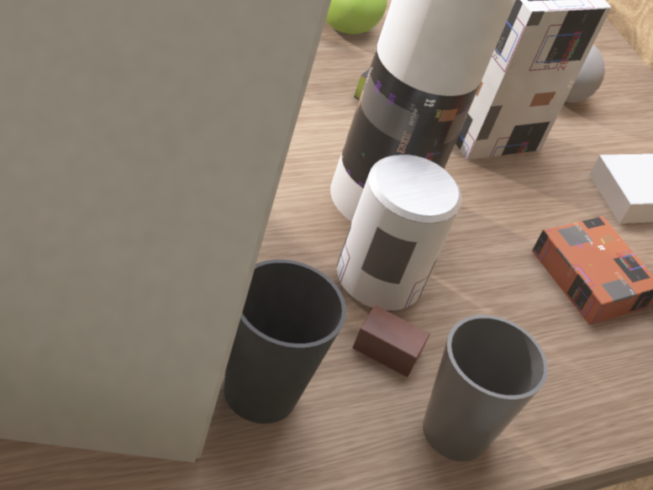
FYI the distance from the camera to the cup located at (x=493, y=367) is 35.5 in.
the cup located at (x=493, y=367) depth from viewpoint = 35.5 in
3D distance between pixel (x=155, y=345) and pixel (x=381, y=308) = 11.6 in
